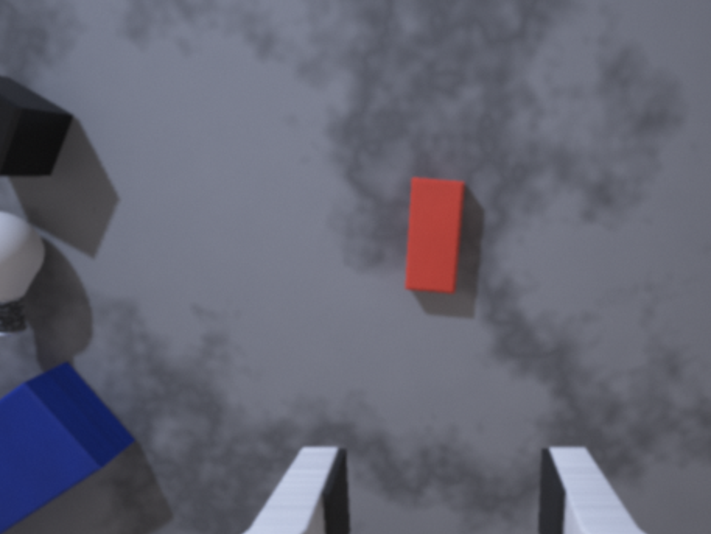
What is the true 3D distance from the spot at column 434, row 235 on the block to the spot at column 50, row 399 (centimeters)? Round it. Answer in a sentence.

Between the spot at column 434, row 235 on the block and the spot at column 50, row 399, the distance is 19 cm.

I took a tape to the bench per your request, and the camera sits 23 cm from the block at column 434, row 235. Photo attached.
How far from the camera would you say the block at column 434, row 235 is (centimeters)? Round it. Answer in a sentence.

Along the camera's viewing axis, the block at column 434, row 235 is 23 cm out.

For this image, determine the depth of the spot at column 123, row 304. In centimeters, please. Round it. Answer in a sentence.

The z-distance from the camera to the spot at column 123, row 304 is 28 cm.

